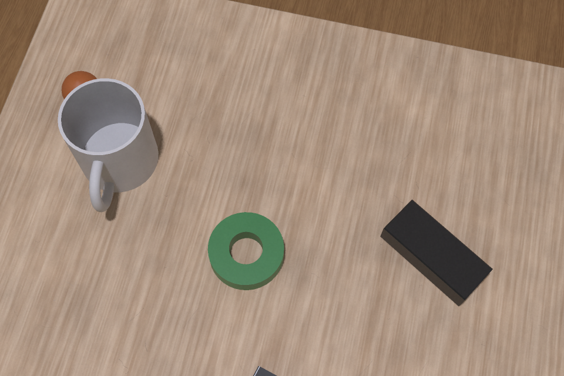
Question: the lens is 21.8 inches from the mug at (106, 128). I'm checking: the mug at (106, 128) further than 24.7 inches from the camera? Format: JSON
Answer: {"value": false}

